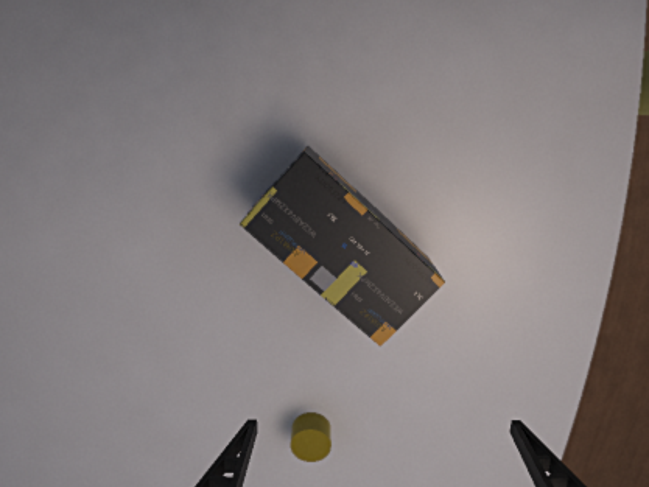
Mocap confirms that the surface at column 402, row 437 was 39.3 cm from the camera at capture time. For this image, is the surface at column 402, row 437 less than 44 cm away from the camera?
Yes.

